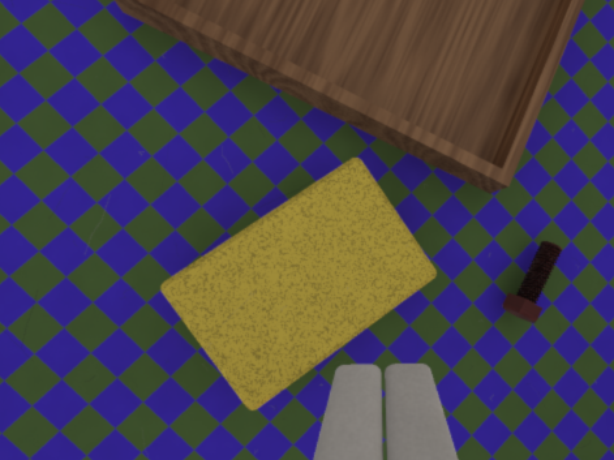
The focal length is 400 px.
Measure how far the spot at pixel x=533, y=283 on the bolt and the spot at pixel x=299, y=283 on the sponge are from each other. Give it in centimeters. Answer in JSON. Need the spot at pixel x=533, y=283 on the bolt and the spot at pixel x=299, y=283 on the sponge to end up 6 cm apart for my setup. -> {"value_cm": 10.5}
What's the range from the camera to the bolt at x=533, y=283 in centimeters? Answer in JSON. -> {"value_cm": 16.6}
